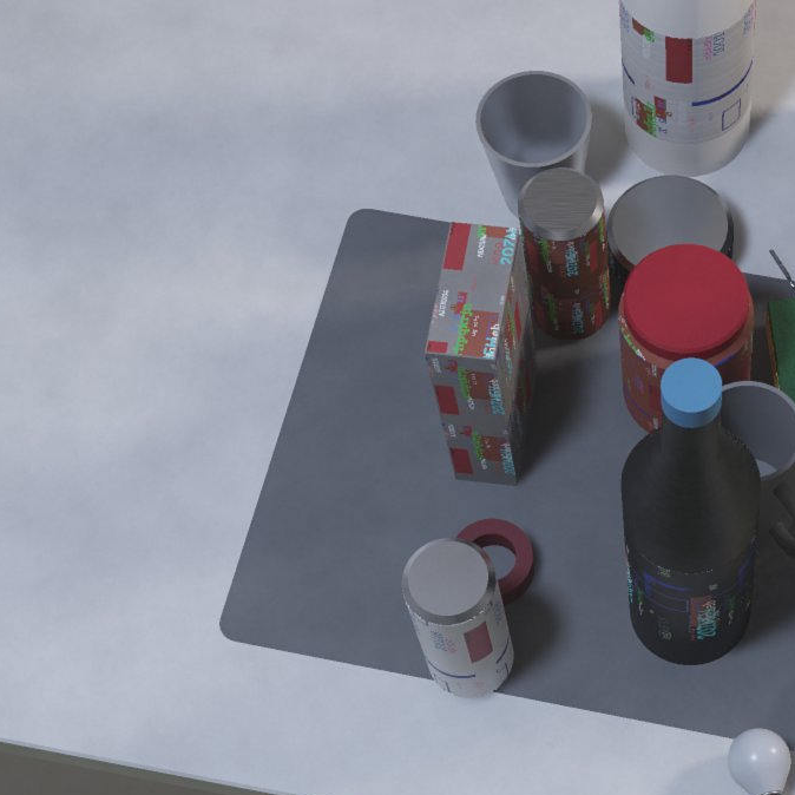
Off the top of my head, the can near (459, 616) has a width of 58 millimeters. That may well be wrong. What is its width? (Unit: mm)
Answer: 50 millimeters
